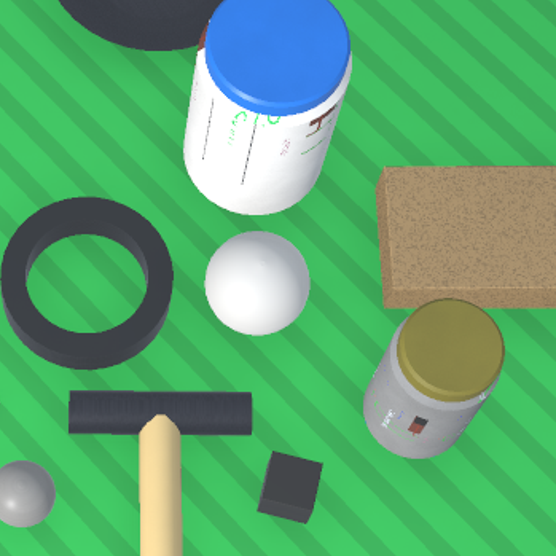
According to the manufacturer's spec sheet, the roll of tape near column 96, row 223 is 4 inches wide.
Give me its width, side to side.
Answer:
4 inches.
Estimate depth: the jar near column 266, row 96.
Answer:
Around 39 inches.
